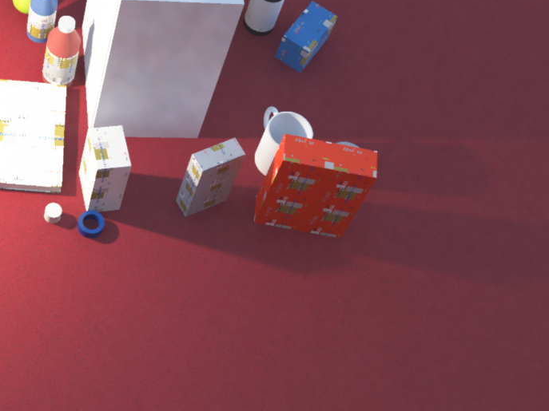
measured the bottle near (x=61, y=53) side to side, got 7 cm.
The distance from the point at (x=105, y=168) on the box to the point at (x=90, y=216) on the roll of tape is 18 cm.
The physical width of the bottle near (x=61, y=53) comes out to 7 cm.
